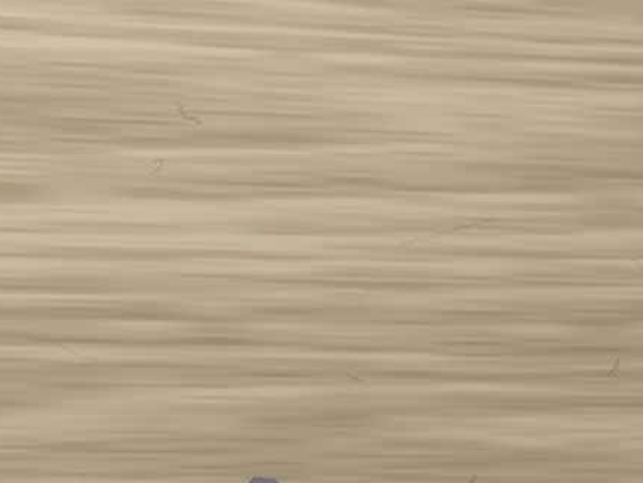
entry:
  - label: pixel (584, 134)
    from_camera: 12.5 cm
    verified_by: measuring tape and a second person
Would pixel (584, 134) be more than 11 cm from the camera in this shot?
yes

